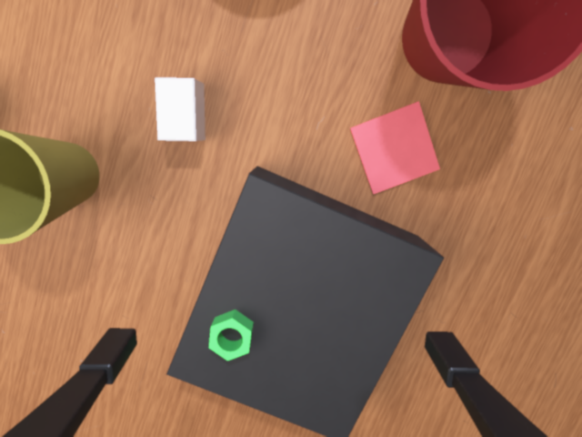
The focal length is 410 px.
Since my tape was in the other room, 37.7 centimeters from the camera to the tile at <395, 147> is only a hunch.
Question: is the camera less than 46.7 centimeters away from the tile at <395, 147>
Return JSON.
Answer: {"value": true}

